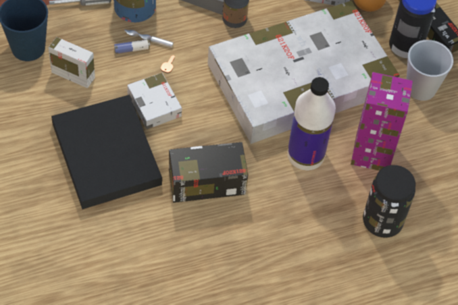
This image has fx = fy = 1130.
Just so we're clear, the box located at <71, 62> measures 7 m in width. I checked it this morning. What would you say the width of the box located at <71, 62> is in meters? 7 m can't be right. It looks like about 0.09 m.
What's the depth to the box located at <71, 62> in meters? 2.03 m
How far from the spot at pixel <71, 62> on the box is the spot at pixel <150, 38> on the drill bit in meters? 0.18 m
